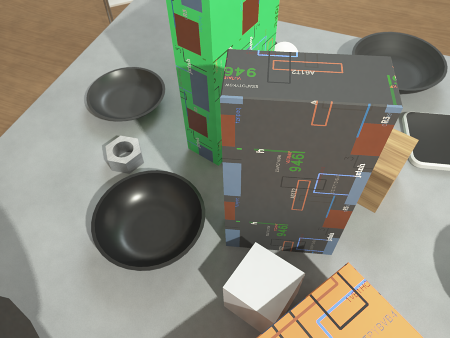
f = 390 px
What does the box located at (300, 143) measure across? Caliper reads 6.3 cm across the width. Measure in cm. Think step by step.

Real span ~ 6.3 cm (given)
No estimate is needed, so the answer is 6.3 cm.
